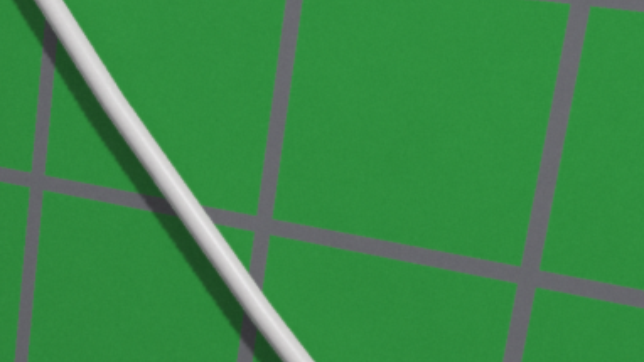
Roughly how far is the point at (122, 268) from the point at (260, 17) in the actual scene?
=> About 0.05m, straight-line.
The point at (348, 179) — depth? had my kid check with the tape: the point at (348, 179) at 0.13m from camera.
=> 0.13m.
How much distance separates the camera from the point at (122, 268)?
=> The depth is 0.14m.
